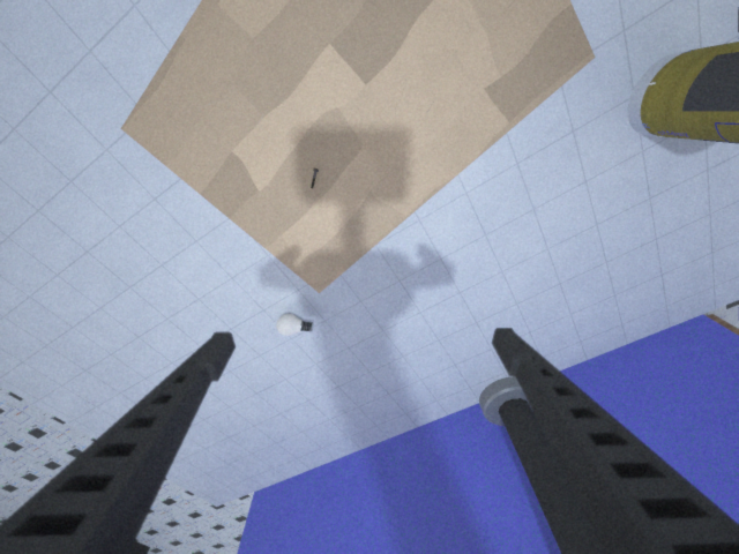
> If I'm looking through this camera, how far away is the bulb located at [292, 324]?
about 36.7 centimetres
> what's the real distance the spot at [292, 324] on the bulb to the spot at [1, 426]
about 224.9 centimetres
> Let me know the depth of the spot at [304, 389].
about 45.5 centimetres
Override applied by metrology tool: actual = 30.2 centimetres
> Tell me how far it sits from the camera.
30.2 centimetres
